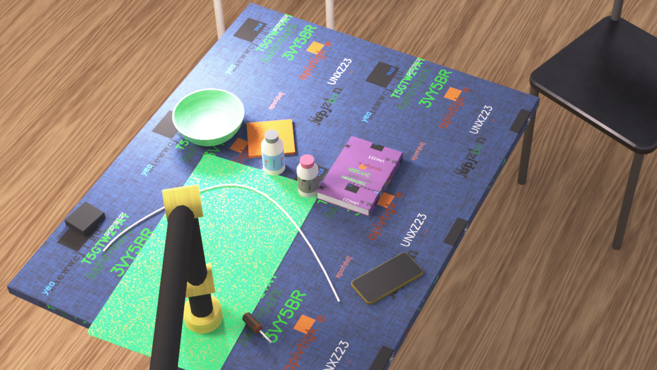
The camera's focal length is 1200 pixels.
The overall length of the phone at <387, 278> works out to 0.14 metres.
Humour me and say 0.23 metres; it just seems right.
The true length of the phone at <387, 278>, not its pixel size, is 0.14 metres.
